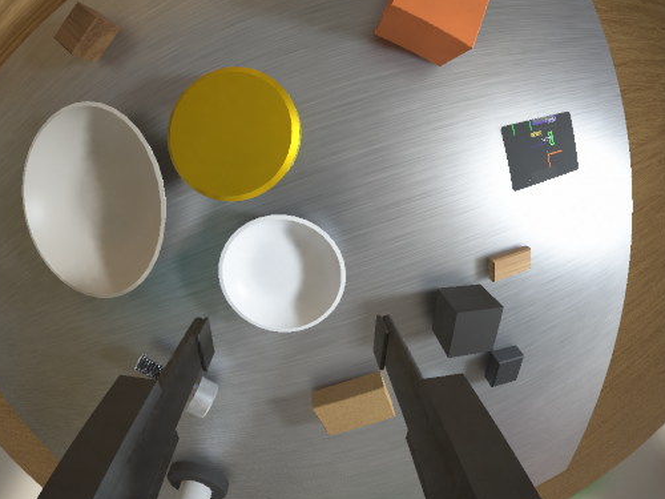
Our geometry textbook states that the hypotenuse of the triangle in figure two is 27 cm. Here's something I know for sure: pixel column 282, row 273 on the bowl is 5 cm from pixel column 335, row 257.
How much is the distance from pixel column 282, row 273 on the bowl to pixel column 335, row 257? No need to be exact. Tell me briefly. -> From what you told me, 5 cm.
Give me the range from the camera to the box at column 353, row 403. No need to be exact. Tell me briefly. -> 29 cm.
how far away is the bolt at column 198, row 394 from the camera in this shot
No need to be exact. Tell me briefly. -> 27 cm from the camera.
